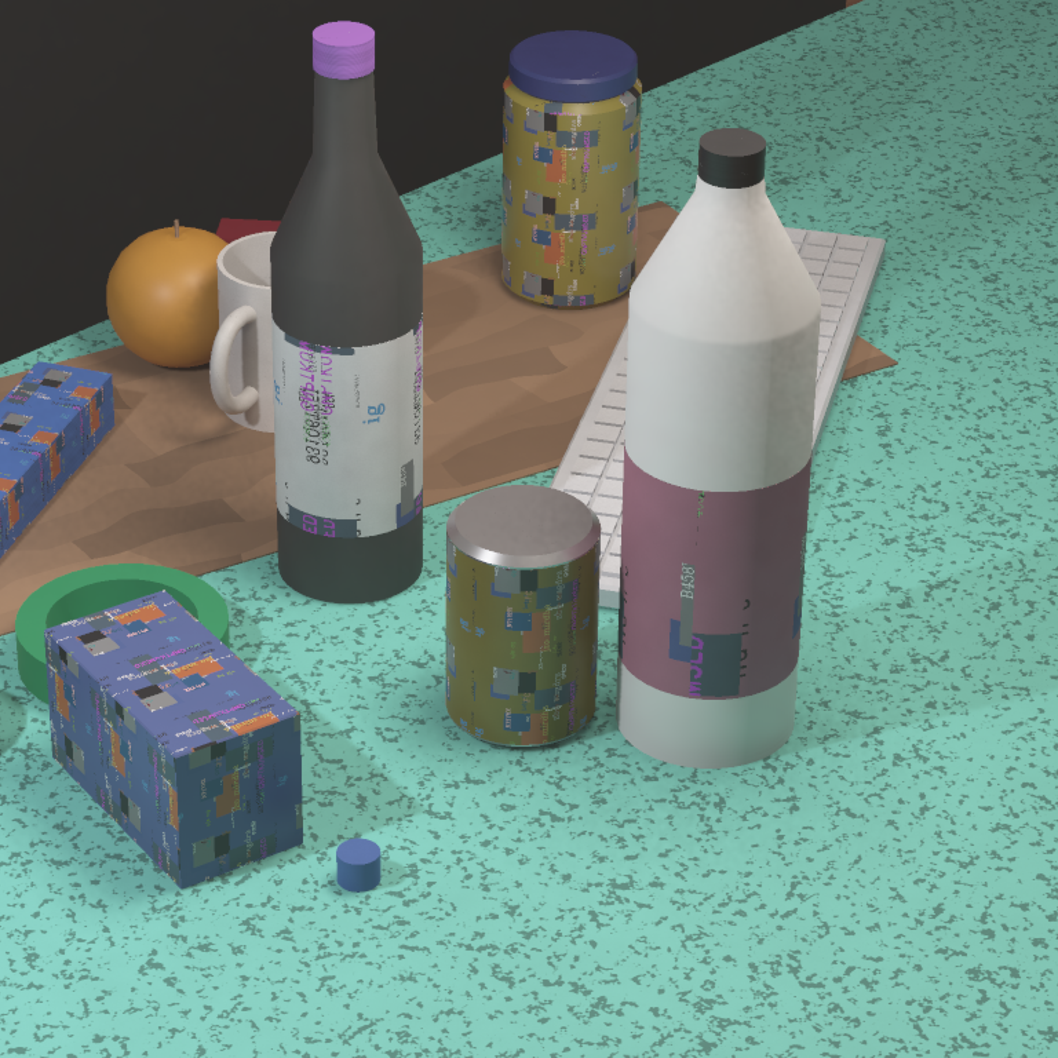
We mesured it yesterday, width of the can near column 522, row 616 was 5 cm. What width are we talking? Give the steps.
Real size = 5.0 cm (your figure)
So the width is 5.0 cm.
